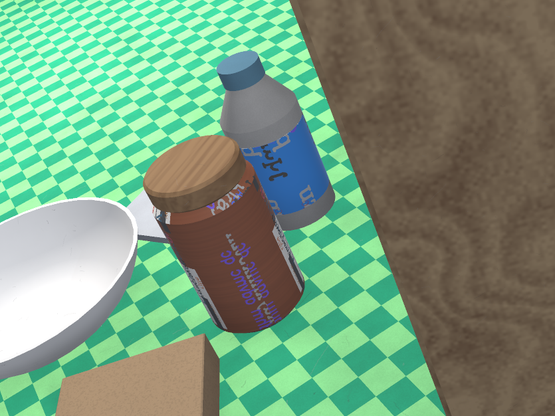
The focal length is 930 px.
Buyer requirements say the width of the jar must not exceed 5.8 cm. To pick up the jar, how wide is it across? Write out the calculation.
Distance ≈ 56.9 cm
Edges: (177, 259), (272, 211)
Size in the image = √((272 - 177)² + (259 - 211)²) = 106 px
Actual size = distance · size in the image / focal length = 56.9 · 106 / 930 = 6.5 cm
